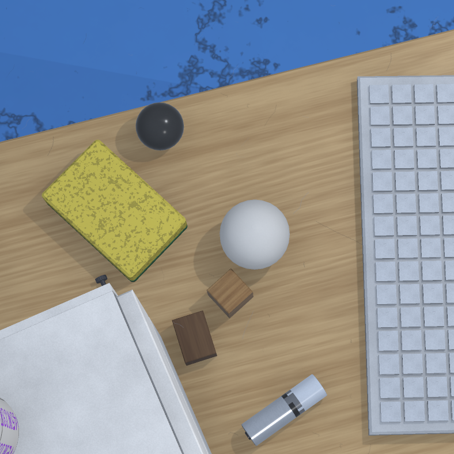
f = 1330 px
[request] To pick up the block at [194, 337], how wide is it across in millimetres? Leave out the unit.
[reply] 26
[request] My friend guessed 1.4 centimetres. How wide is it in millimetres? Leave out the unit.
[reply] 26
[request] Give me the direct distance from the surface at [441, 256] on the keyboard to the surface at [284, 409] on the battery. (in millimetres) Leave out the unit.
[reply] 181
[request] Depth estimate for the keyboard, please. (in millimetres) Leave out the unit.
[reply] 1093
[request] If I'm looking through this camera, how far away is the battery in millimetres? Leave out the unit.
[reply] 1055
